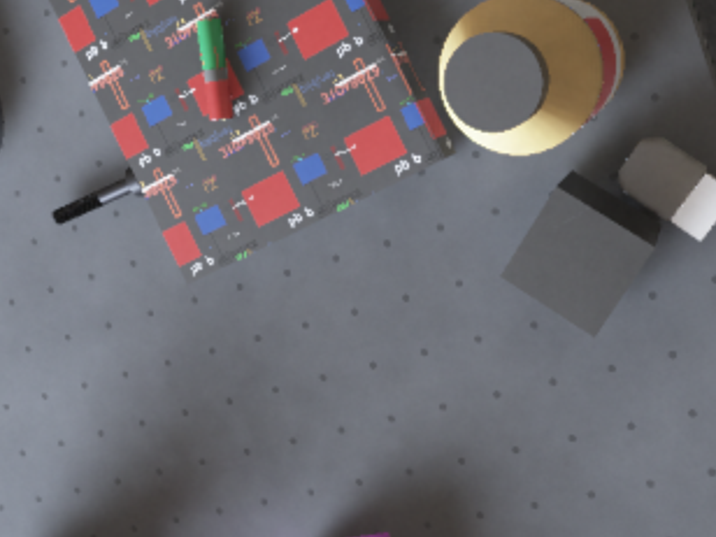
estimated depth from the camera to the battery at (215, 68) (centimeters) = 44.4
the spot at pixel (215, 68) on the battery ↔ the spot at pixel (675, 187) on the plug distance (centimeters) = 19.8
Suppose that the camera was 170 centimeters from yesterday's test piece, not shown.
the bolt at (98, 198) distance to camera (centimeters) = 50
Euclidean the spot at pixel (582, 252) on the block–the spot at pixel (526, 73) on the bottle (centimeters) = 11.5
